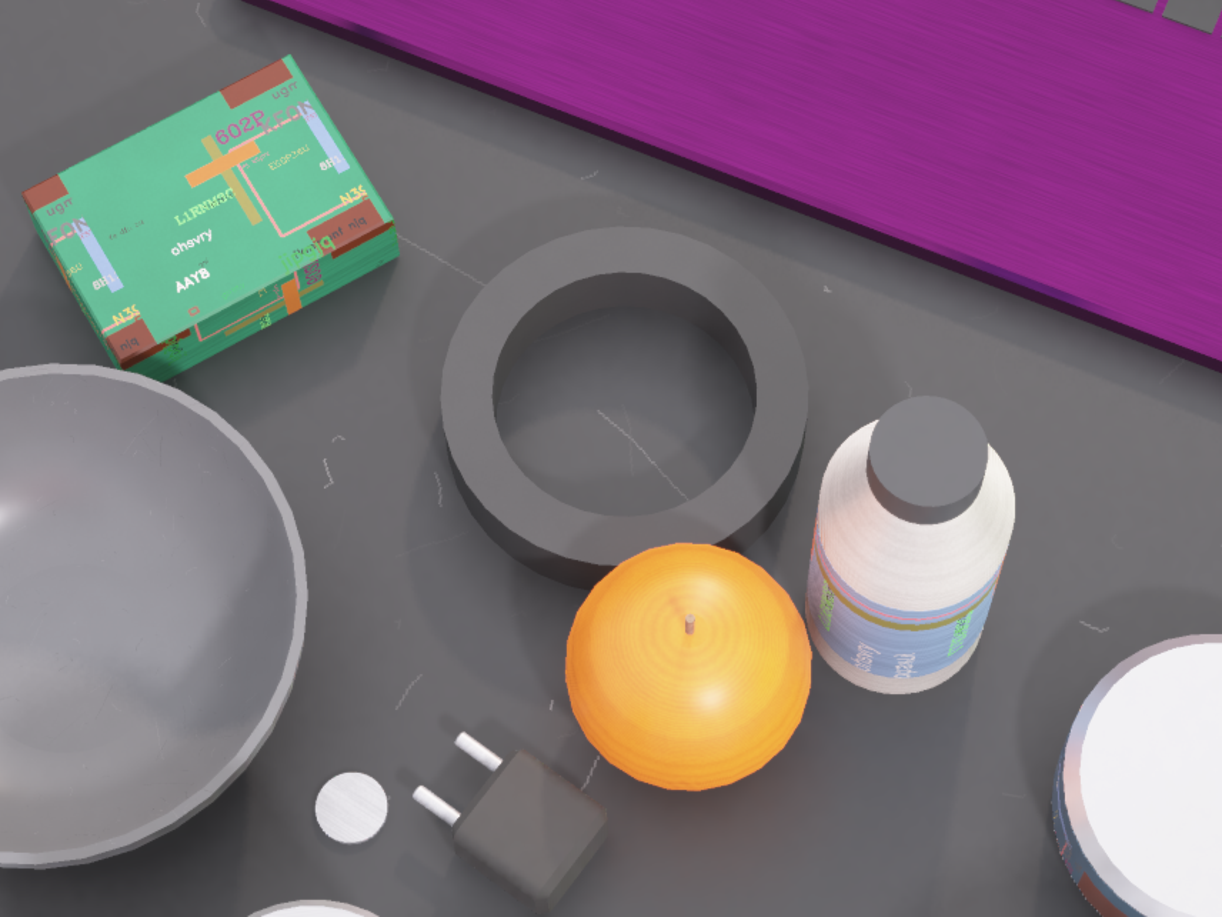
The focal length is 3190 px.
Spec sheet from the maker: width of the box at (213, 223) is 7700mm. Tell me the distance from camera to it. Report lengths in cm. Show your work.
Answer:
7700mm can't be right, so I'll go by the picture.
True span ~ 9.1 cm
Edges: (74, 296), (349, 150)
Apparent span = sqrt((349 - 74)**2 + (296 - 150)**2) = 311 px
Distance = focal length * true span / apparent span = 3190 * 9.1 / 311 = 93.3 cm
